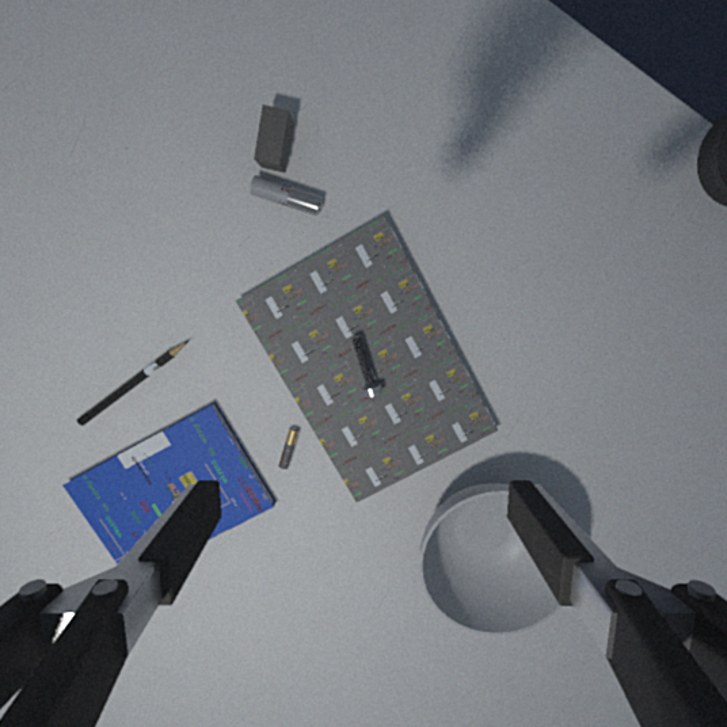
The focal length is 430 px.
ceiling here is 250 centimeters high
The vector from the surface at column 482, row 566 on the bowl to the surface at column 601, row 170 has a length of 41.9 centimeters.
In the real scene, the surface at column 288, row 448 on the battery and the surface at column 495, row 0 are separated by 46 centimeters, point to point.
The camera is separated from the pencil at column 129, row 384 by 43.9 centimeters.
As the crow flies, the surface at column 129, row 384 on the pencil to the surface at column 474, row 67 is 44.9 centimeters.
